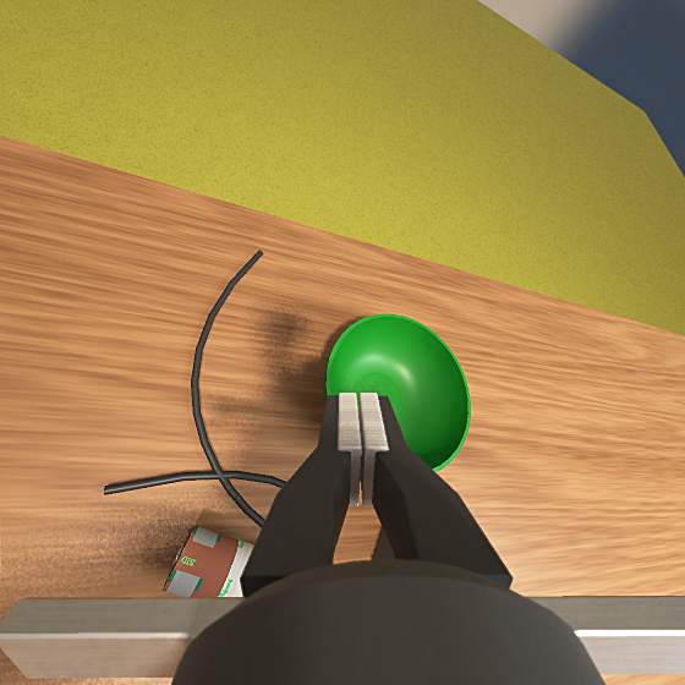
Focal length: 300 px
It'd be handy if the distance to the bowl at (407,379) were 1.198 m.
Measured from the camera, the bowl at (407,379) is 0.291 m away.
